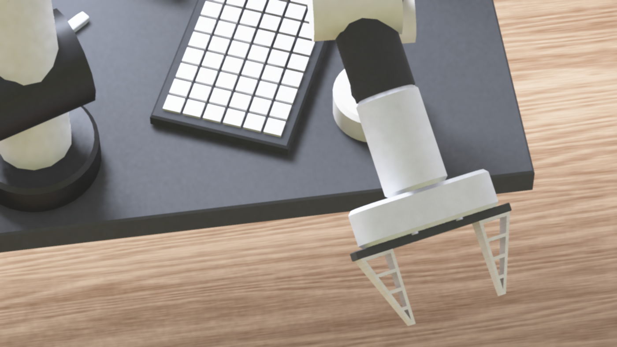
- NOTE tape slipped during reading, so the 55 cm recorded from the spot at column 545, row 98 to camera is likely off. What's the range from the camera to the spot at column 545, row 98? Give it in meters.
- 3.08 m.
